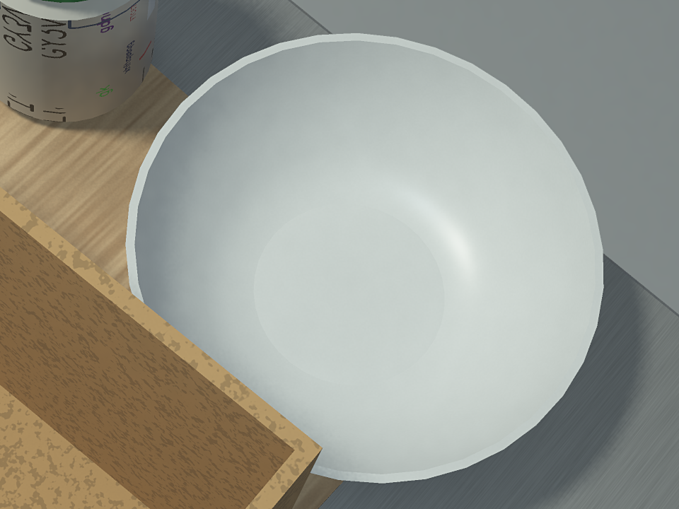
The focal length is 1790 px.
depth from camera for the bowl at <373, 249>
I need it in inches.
26.1 inches
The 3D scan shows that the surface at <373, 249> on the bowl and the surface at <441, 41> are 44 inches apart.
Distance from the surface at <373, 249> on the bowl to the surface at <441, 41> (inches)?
44 inches
